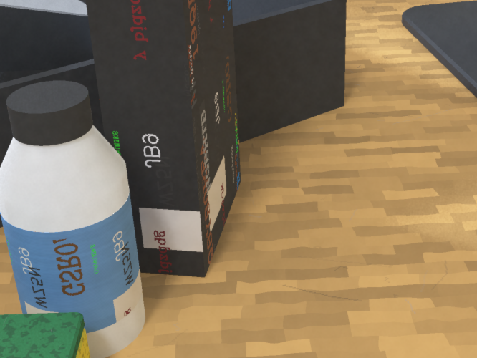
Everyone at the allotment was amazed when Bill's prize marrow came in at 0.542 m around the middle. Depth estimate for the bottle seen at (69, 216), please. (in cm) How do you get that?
True span ~ 9.1 cm
Edge pixels: (47, 81), (78, 312)
Apparent span = sqrt((78 - 47)**2 + (312 - 81)**2) = 233 px
Focal length ~ 810 px
Distance from the camera = focal length * true span / apparent span = 810 * 9.1 / 233 = 31.6 cm
